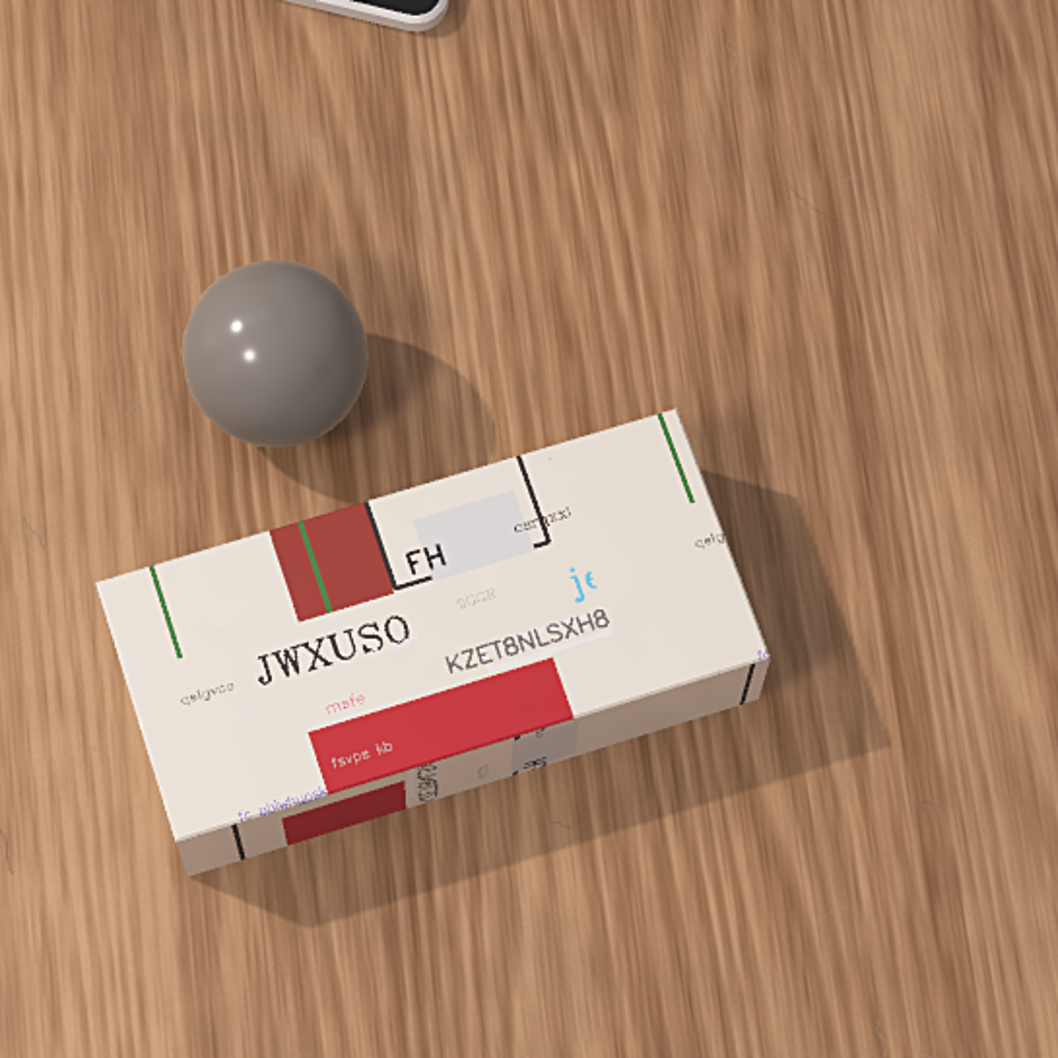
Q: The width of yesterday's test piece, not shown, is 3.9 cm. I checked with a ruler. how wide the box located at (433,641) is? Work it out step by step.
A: Depth: about 88.2 cm
Edges: (394, 494), (483, 784)
Size in the image = sqrt((483 - 394)^2 + (784 - 494)^2) = 303 px
Focal length: about 2980 px
Real size = depth * size in the image / focal length = 88.2 * 303 / 2980 = 9.0 cm
